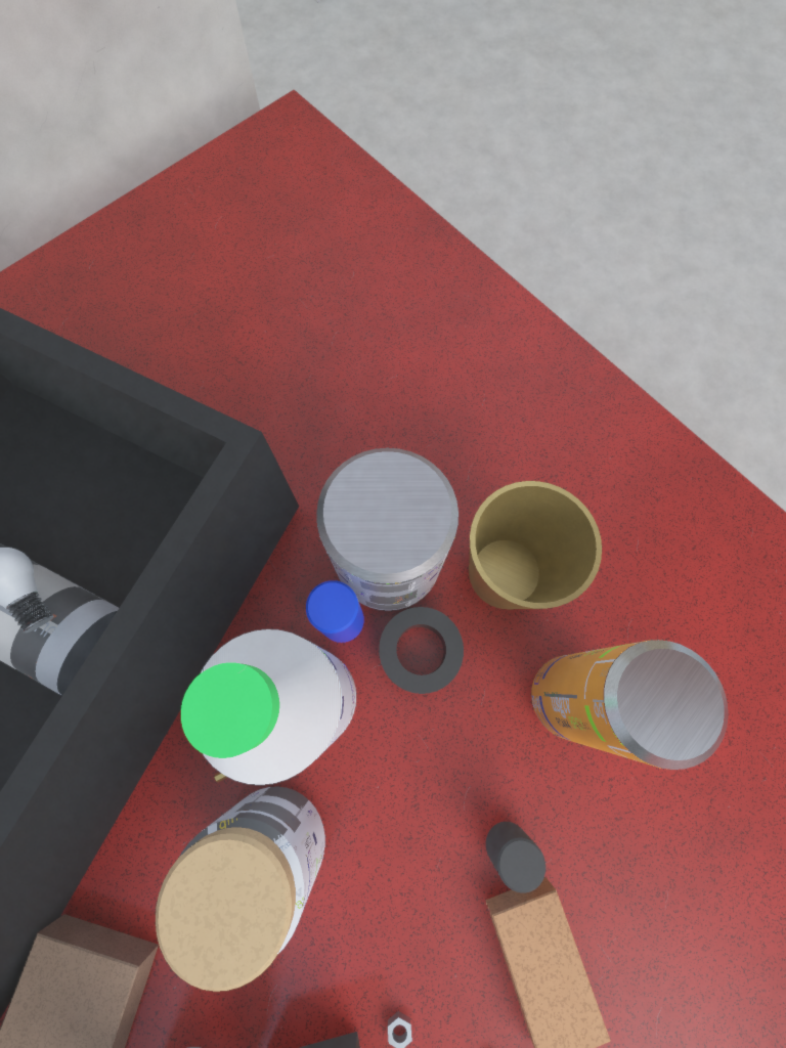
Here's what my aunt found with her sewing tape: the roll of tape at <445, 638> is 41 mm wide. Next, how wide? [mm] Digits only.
41

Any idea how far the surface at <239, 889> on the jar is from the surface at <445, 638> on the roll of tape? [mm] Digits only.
135

